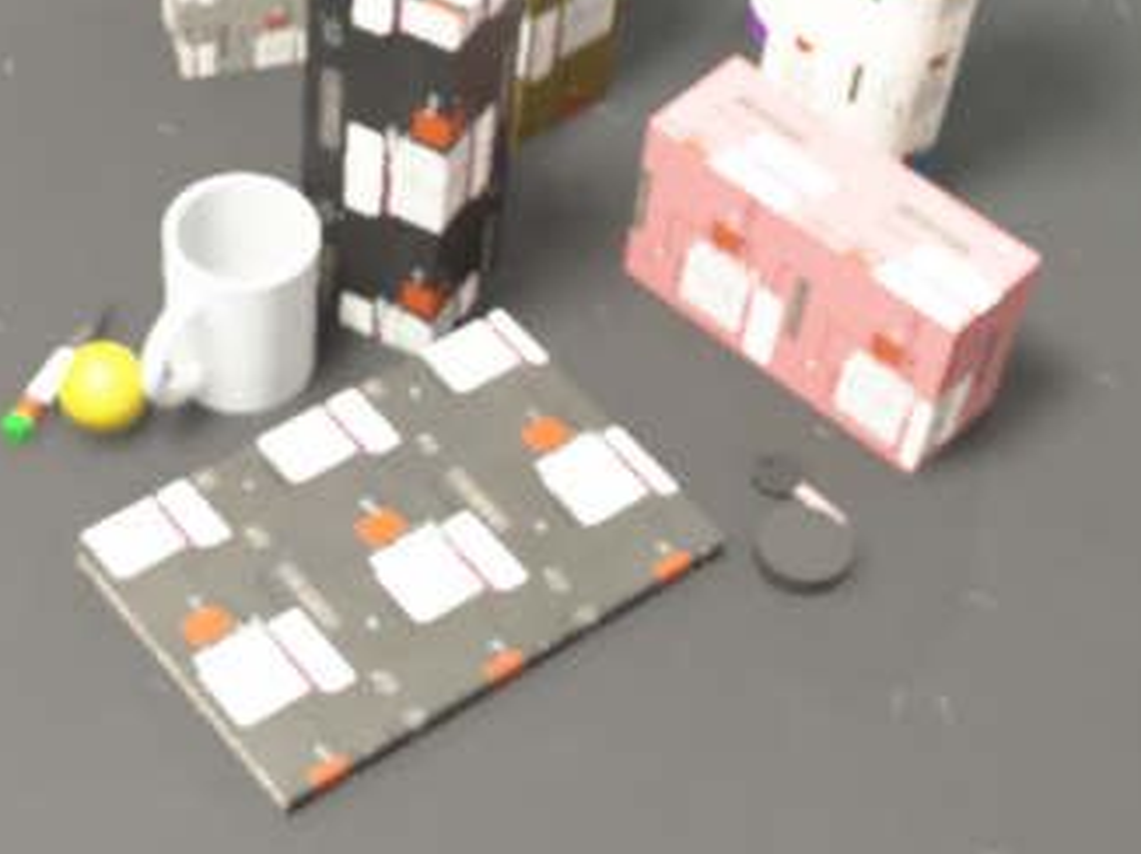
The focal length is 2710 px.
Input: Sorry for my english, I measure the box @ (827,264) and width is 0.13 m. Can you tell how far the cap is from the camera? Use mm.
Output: 1401 mm.
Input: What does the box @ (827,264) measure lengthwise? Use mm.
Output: 222 mm.
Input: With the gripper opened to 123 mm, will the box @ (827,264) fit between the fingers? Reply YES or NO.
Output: NO.
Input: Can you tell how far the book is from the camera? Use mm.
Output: 1388 mm.
